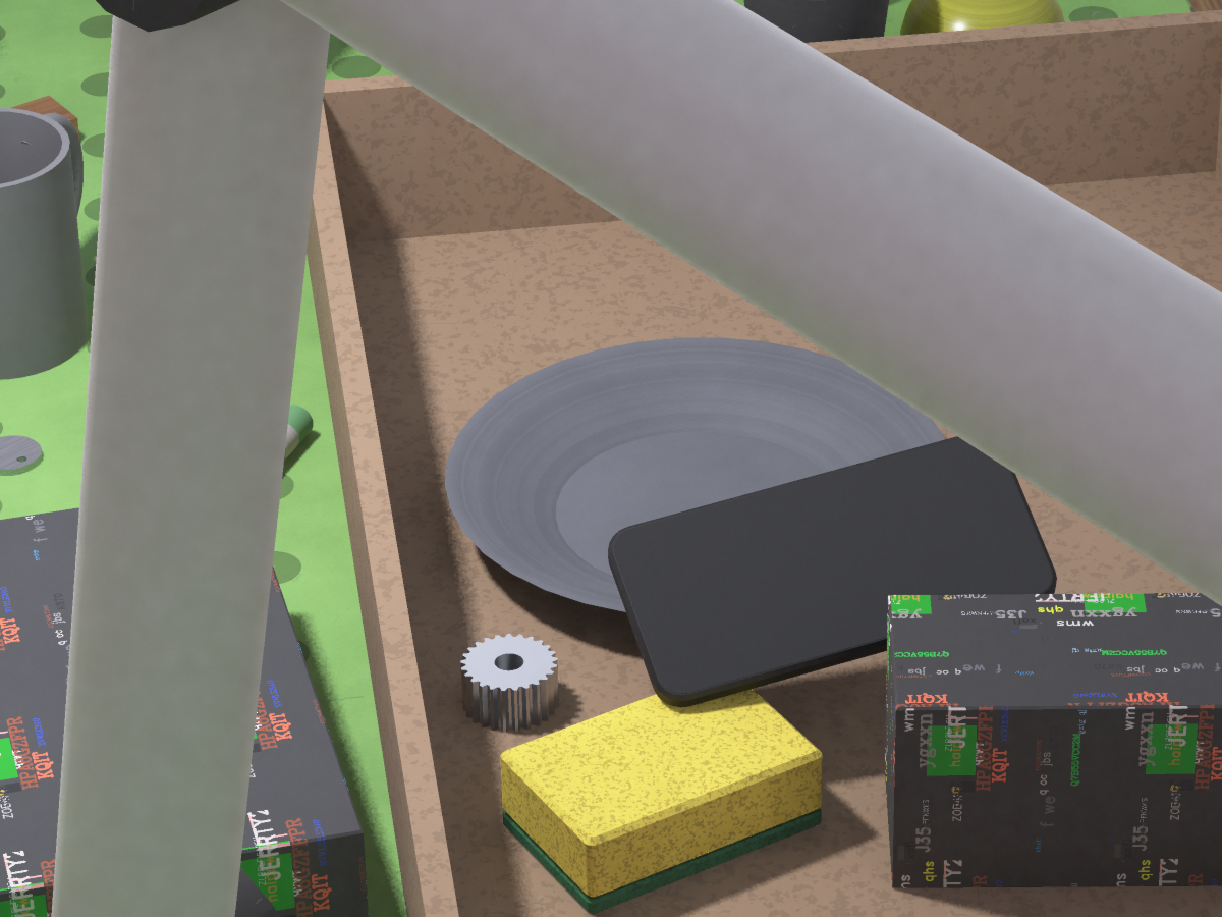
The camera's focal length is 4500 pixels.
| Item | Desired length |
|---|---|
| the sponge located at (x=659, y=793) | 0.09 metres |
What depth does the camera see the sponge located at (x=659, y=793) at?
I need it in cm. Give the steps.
Actual span ≈ 10.2 cm
Edges: (522, 843), (799, 733)
Apparent span = √((799 - 522)² + (843 - 733)²) = 298 px
Depth = focal length · actual span / apparent span = 4500 · 10.2 / 298 = 154.0 cm
